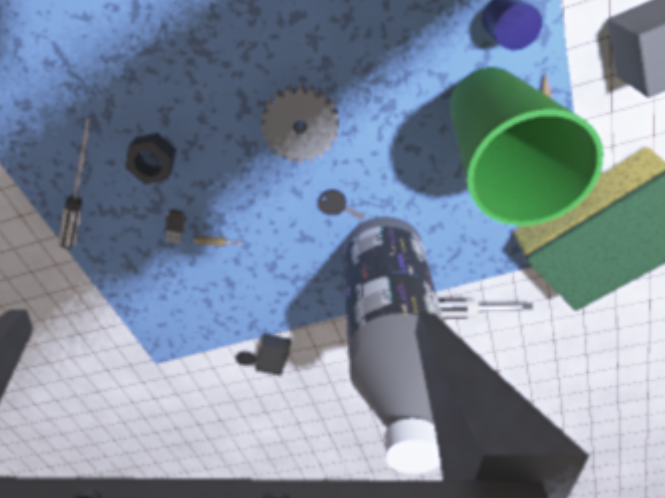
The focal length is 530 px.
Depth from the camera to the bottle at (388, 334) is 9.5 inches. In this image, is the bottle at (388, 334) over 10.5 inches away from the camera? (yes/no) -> No
